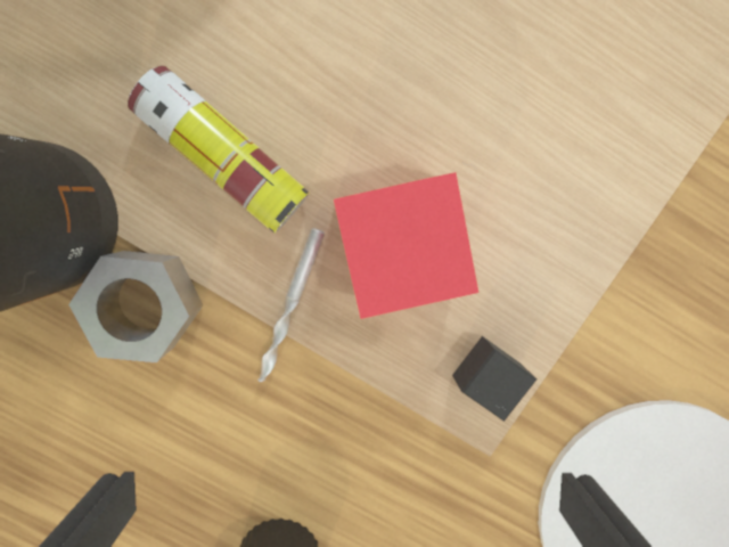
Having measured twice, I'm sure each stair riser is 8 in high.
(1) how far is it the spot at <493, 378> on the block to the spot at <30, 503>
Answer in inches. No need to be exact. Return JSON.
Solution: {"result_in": 8}
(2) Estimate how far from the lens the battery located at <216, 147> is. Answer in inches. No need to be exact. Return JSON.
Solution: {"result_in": 8}
